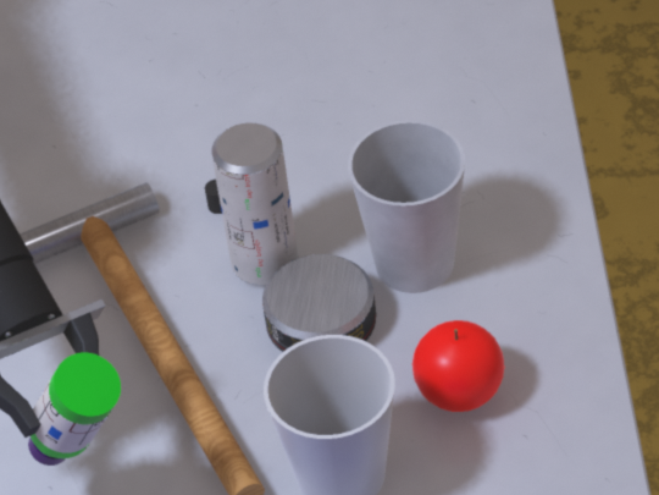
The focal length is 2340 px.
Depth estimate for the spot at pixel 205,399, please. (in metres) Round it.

1.7 meters

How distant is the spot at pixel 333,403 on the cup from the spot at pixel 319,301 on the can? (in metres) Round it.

0.1 meters

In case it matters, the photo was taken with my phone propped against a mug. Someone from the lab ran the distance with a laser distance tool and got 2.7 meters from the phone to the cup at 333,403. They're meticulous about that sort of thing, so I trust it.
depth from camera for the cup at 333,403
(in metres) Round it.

2.7 meters

